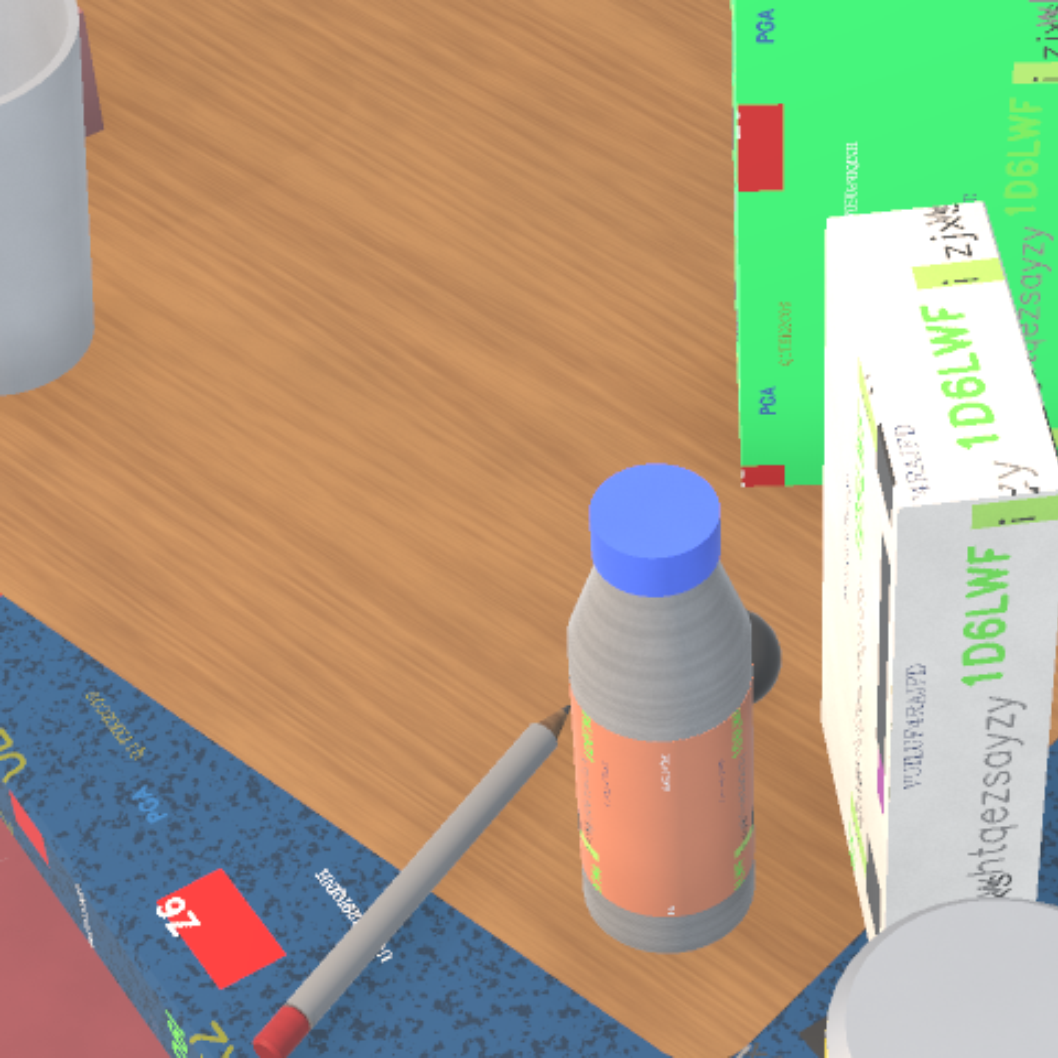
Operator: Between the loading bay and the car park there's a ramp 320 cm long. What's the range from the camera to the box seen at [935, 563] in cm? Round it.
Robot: 80 cm
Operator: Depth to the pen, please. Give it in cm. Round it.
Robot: 93 cm
